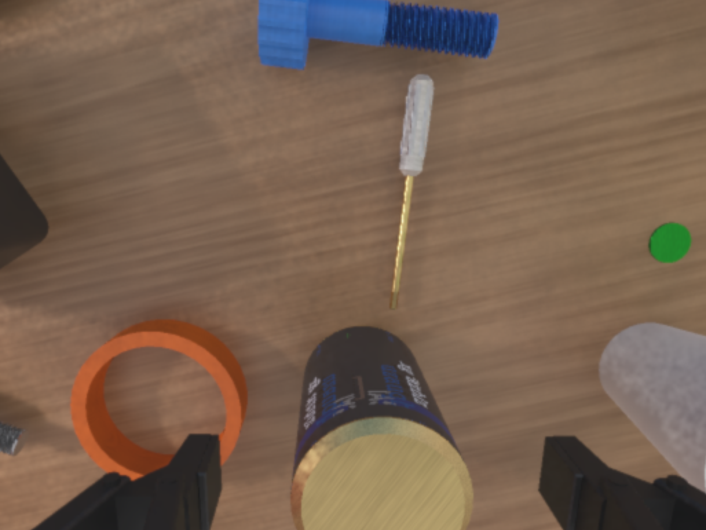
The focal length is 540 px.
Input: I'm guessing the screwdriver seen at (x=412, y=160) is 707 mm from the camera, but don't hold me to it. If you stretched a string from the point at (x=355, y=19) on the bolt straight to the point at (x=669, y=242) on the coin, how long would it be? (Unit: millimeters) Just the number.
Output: 203
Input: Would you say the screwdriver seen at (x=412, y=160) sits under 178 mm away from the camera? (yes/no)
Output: No
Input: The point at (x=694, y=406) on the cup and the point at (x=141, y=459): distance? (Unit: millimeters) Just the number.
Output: 276
